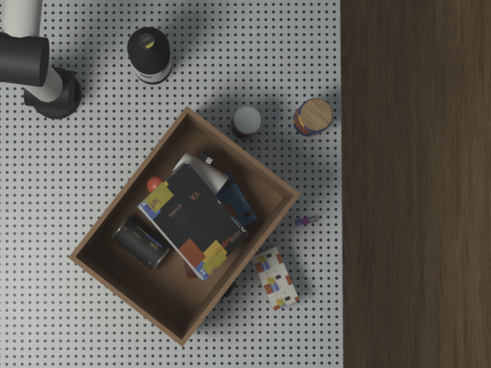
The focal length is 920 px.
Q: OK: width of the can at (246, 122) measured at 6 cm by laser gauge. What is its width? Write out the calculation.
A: Real size = 6.0 cm, as given
So the width is 6.0 cm.
